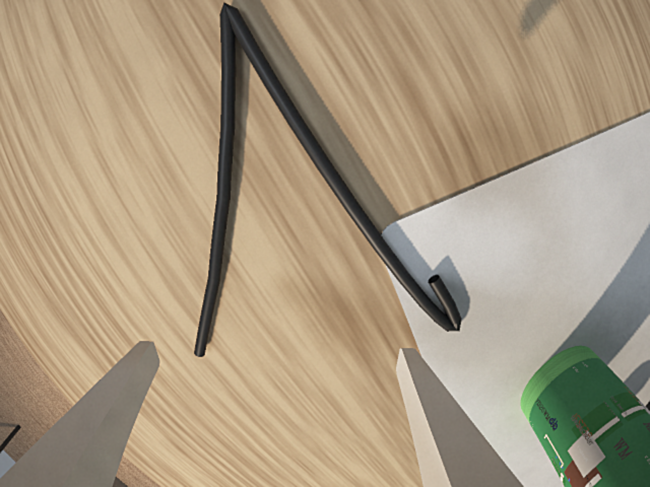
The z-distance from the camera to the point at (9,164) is 0.138 m.
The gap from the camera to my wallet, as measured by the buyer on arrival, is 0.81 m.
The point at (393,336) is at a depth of 0.166 m.
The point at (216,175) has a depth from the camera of 0.141 m.
